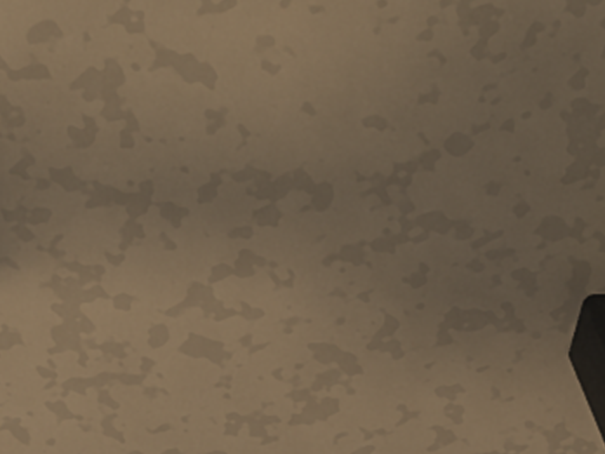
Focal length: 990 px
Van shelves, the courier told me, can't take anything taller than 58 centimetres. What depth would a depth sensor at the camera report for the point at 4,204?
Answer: About 11.2 centimetres.
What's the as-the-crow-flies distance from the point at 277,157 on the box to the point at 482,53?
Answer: I'd say 2.4 centimetres.
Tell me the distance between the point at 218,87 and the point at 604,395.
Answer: roughly 5.2 centimetres
